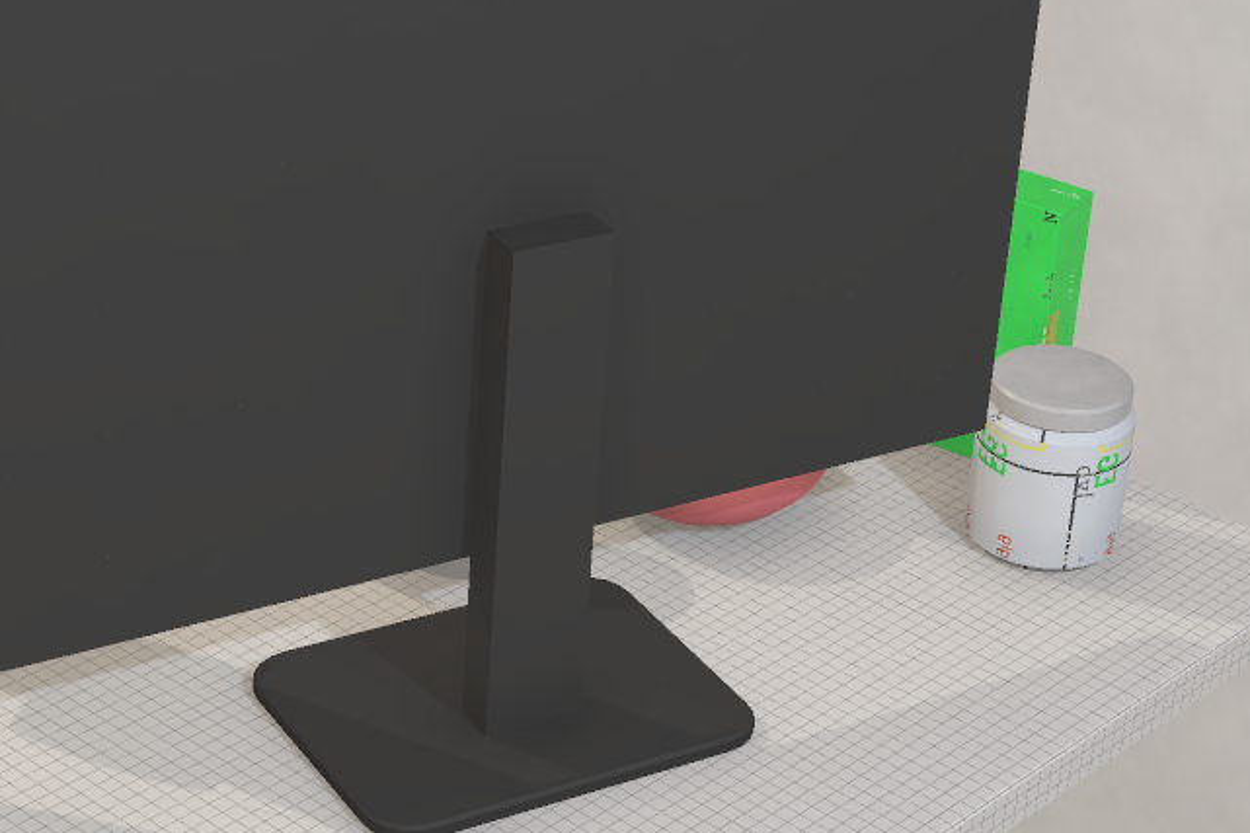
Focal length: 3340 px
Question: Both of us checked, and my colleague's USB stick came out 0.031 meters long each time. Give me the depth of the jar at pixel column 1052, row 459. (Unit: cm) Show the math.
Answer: Actual span ≈ 12.8 cm
Edges: (1034, 570), (1067, 347)
Span in pixels = √((1067 - 1034)² + (570 - 347)²) = 225 px
Depth = focal length × actual span / span in pixels = 3340 × 12.8 / 225 = 190.0 cm
